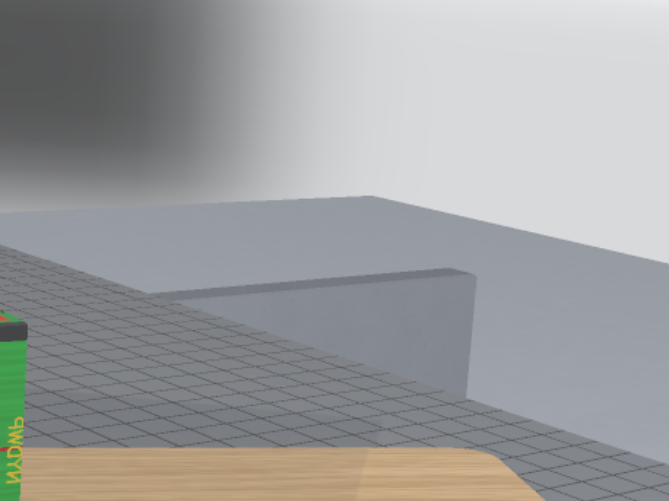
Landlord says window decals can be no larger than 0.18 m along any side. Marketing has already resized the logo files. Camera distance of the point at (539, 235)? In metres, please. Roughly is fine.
6.12
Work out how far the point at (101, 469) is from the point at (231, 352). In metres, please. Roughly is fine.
0.2
